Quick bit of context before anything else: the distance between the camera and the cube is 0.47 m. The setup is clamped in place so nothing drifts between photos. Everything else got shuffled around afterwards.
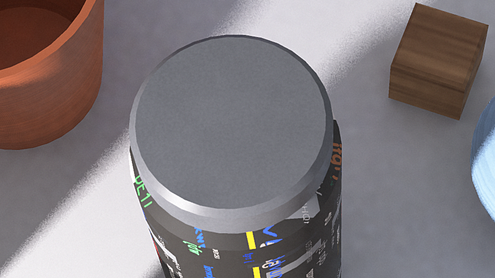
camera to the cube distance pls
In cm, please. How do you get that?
Distance from the camera ≈ 47.0 cm (given)
There's nothing to calculate: the depth is 47.0 cm.
